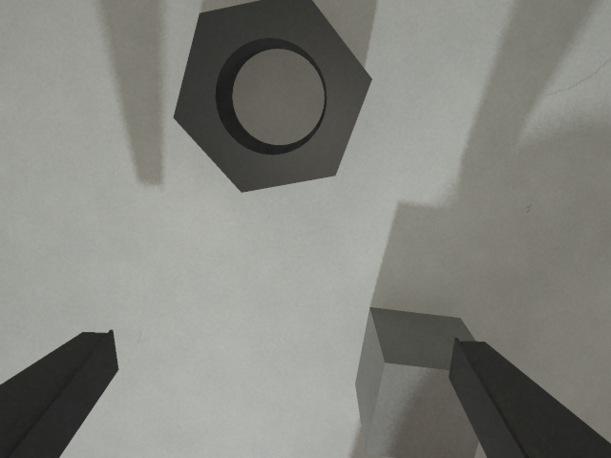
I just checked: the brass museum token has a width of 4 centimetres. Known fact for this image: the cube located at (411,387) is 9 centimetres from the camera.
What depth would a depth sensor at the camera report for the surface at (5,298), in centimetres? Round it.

11 centimetres.

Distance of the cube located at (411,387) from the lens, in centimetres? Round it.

9 centimetres.

